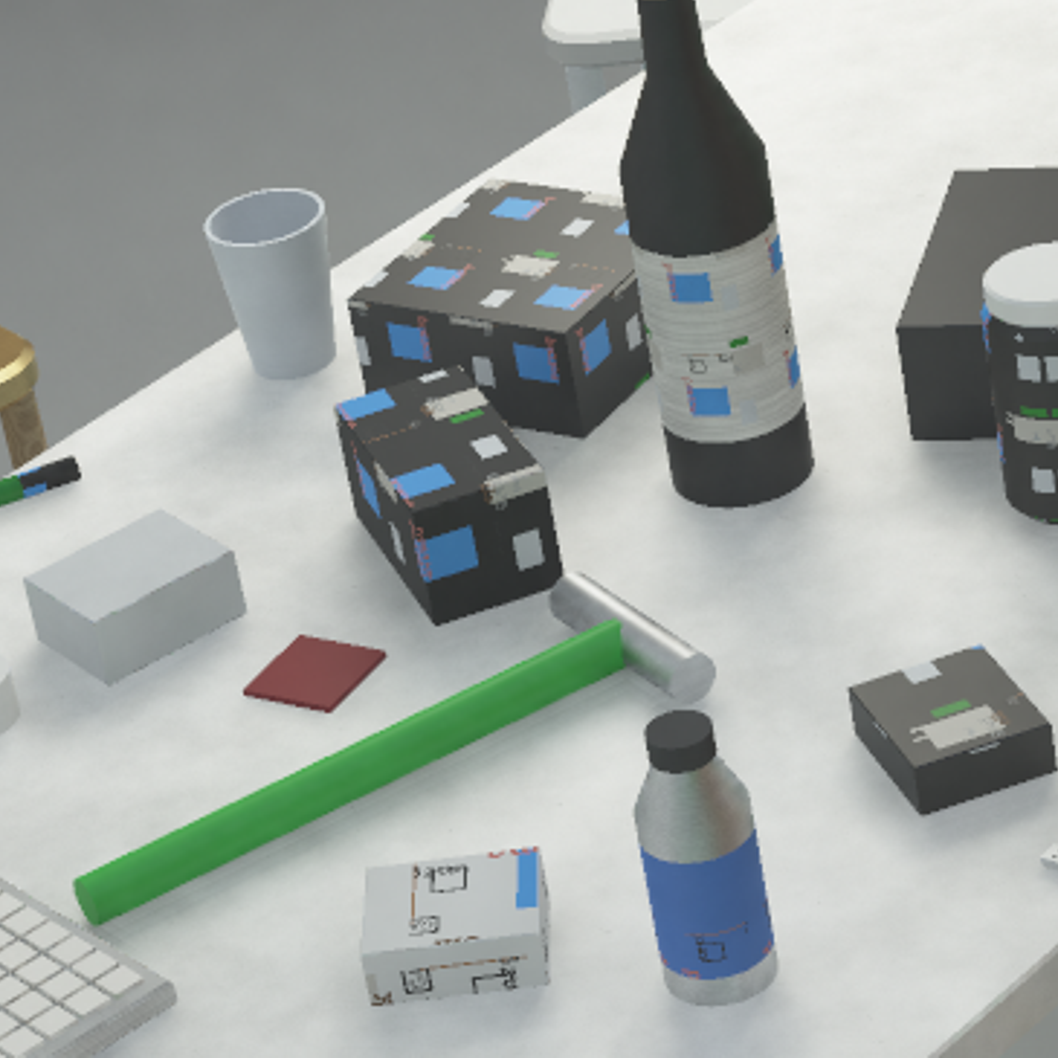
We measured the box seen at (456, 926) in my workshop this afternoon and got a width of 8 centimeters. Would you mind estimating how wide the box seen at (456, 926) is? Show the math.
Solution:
Real size = 8.0 cm (your figure)
Answer: 8.0 cm
